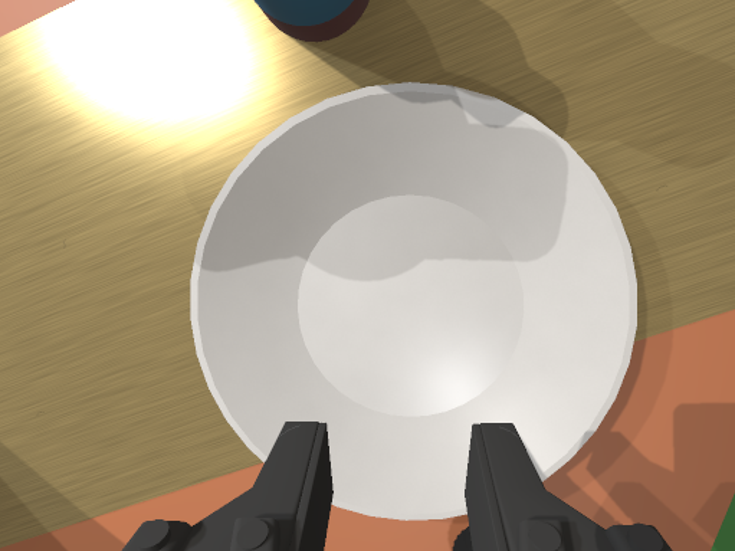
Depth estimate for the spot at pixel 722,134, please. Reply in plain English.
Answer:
Looks like 16.5 cm.
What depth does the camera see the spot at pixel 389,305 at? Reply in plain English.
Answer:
Approximately 18.8 cm.
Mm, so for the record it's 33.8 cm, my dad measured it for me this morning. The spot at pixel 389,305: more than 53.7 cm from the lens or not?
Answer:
No
